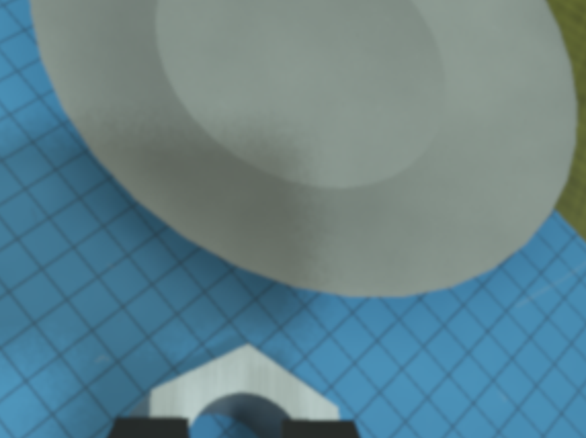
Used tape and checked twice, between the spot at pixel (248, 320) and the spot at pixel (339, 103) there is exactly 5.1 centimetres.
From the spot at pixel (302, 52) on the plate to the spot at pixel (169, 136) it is 4.1 centimetres.
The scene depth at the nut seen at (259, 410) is 14.2 centimetres.
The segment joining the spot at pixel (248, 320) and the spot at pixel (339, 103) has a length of 5.1 centimetres.
